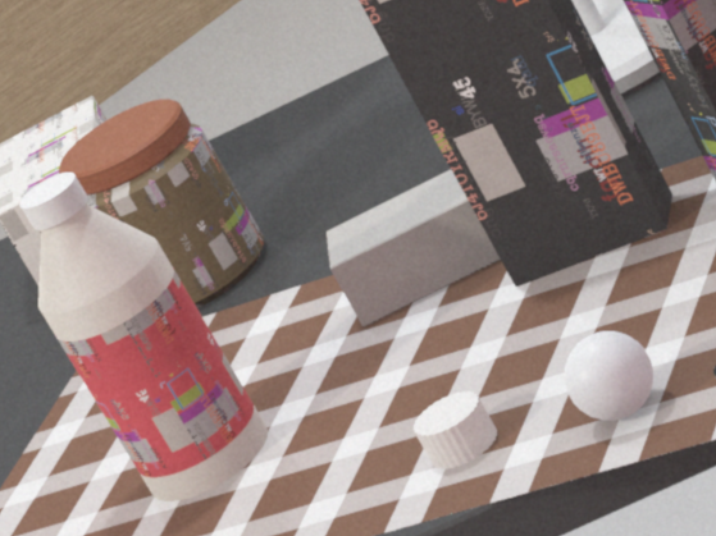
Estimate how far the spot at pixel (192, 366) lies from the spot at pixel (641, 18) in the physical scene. My estimate is 0.9 ft.
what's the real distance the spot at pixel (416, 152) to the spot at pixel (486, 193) The distance is about 0.8 ft.
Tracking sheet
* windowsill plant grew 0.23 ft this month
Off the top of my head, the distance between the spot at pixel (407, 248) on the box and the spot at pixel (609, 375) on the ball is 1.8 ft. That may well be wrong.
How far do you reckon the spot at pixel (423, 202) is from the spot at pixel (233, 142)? About 1.2 ft, straight-line.
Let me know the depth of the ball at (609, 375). About 4.9 ft from the camera.
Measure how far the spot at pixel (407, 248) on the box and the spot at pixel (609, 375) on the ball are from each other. Approximately 0.9 ft.
